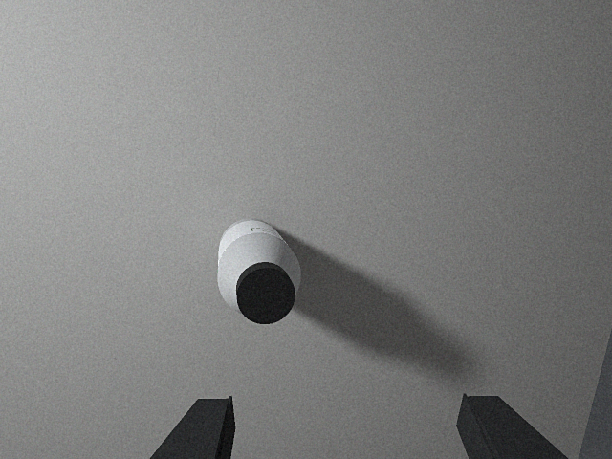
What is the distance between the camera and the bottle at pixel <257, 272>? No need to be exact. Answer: roughly 0.21 m
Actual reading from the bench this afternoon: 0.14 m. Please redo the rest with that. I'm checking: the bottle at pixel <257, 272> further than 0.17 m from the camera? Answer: no
